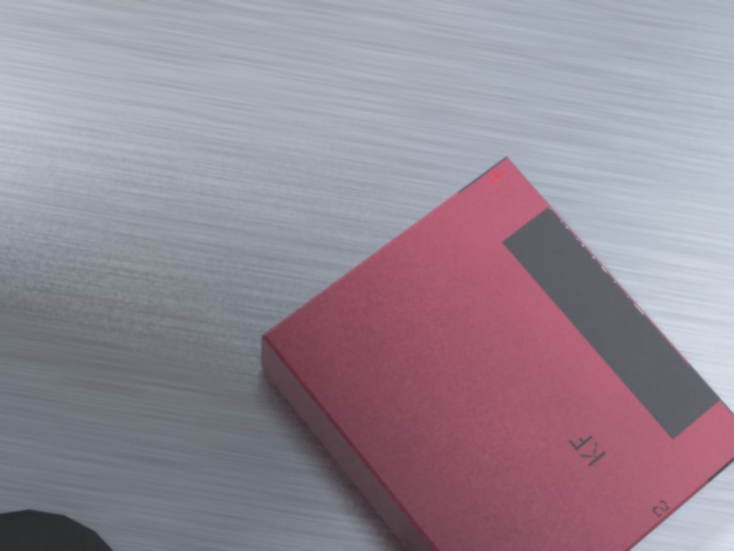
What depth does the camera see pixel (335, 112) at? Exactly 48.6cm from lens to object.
48.6cm.
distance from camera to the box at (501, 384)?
42.2cm.
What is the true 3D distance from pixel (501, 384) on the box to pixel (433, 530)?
4.7cm.
